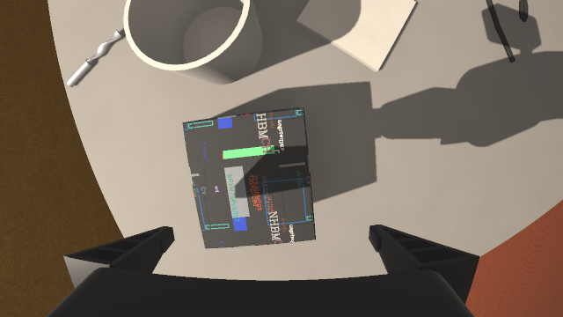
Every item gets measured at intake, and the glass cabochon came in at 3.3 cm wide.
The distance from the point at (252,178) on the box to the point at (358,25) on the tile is 15.1 cm.
